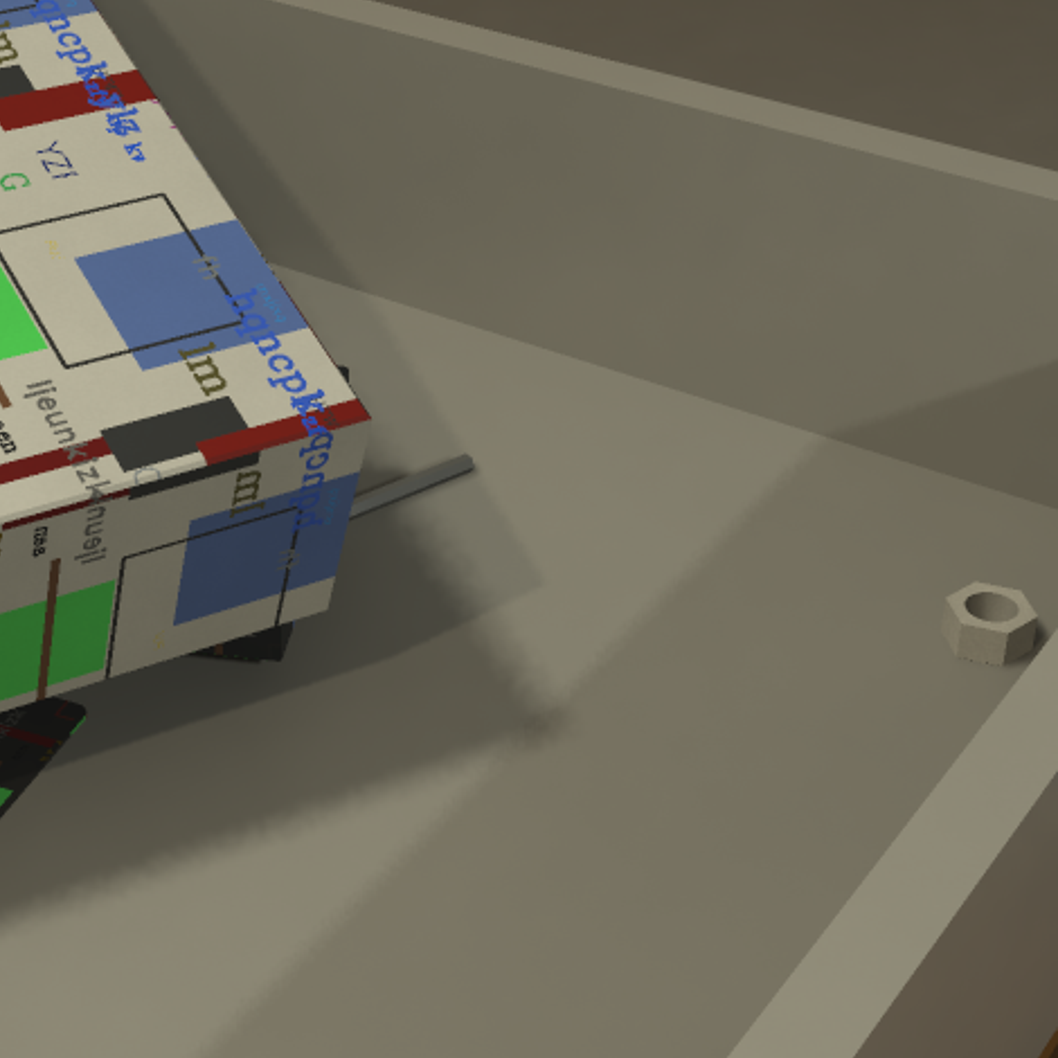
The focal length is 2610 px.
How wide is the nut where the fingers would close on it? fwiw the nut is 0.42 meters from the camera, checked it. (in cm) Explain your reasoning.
Depth = 42.0 cm (from the question)
Opposite edges: (945, 615), (1033, 633)
Size in the image = √((1033 − 945)² + (633 − 615)²) = 90 px
Actual size = depth × size in the image / focal length = 42.0 × 90 / 2610 = 1.4 cm
